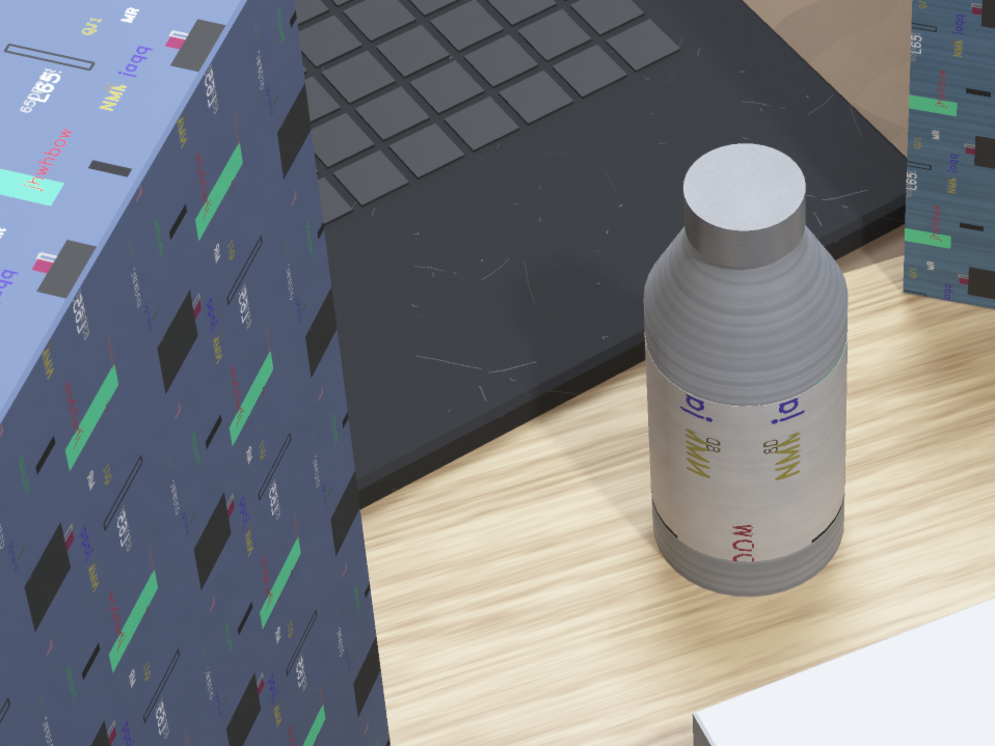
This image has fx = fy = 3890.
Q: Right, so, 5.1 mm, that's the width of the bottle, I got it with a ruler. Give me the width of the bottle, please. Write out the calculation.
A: 5.1 mm can't be right, so I'll go by the picture.
Distance from the camera: about 98.6 cm
Endpoints: (646, 369), (846, 369)
Span in pixels = 846 - 646 = 200 px
Real span = distance from the camera * span in pixels / focal length = 98.6 * 200 / 3890 = 5.1 cm
